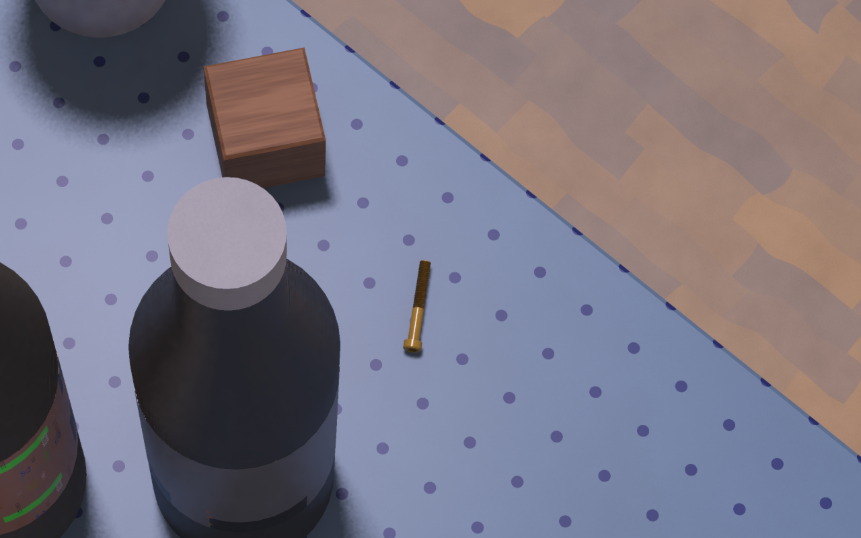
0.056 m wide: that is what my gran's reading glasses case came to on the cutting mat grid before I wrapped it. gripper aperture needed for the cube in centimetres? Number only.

3.6

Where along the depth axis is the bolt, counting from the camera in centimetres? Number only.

93.5

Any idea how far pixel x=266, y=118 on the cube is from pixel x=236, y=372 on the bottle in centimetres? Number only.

18.9

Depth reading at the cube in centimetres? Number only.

92.4

